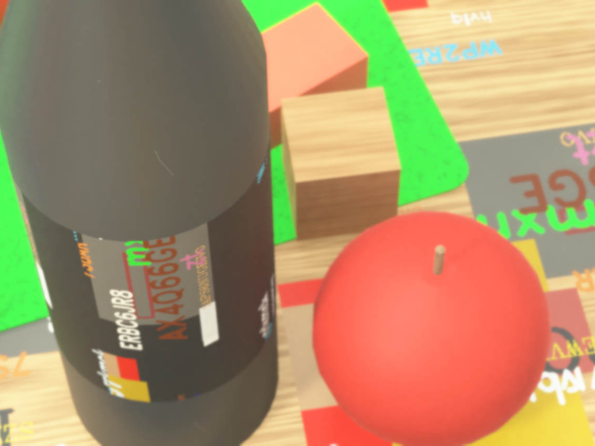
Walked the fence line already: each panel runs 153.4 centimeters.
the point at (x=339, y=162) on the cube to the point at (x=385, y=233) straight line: 4.7 centimeters
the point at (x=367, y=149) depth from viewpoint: 46.6 centimeters
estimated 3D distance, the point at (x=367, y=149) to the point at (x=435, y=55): 7.4 centimeters
